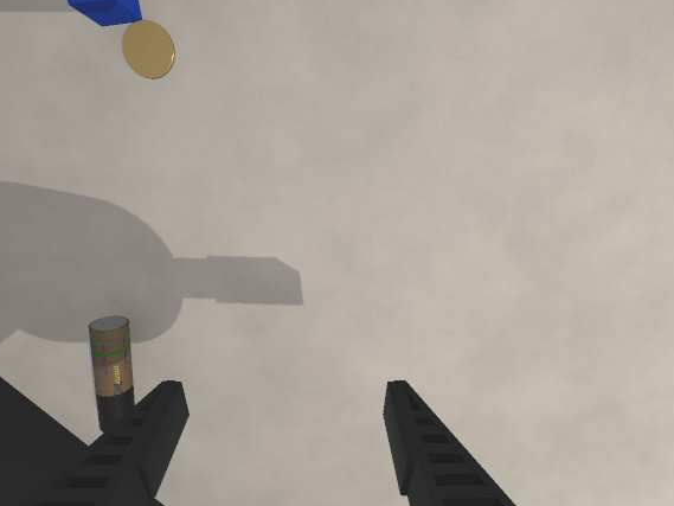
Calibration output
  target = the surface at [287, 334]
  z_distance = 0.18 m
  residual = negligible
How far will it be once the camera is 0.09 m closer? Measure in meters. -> That would be 0.09 m.
